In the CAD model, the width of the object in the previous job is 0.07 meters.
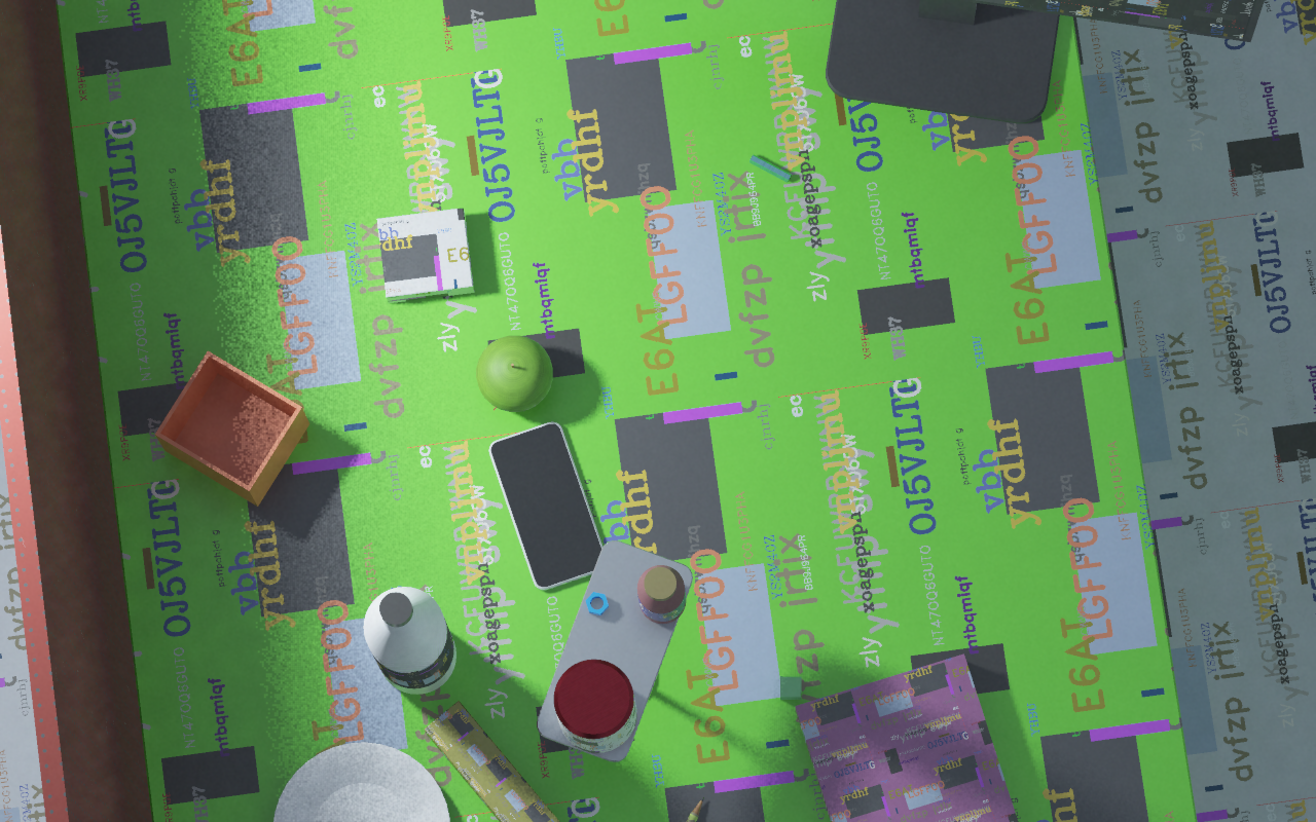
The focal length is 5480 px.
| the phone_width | 0.07 meters |
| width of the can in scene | 0.07 meters |
